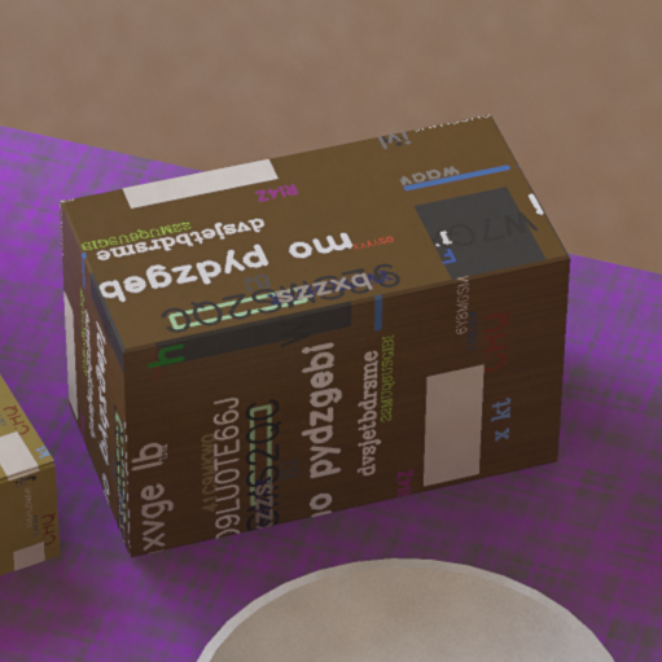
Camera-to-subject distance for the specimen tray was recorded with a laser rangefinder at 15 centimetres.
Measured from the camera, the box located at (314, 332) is 108 centimetres away.
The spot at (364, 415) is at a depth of 110.7 centimetres.
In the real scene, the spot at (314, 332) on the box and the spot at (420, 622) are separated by 8.3 centimetres, point to point.
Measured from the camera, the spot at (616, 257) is 149 centimetres away.
